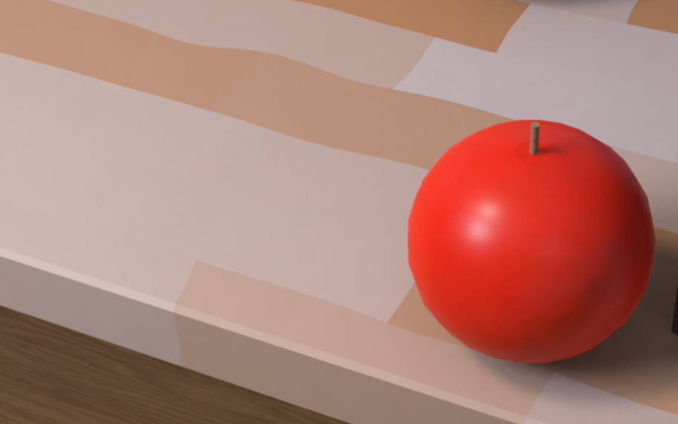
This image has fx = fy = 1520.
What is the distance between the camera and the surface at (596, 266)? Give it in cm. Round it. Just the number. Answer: 43
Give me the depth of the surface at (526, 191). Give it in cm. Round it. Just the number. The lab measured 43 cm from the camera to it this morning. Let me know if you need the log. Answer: 43
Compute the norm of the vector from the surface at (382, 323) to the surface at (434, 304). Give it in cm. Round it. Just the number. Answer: 4
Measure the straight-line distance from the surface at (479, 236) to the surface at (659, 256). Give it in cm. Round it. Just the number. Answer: 10
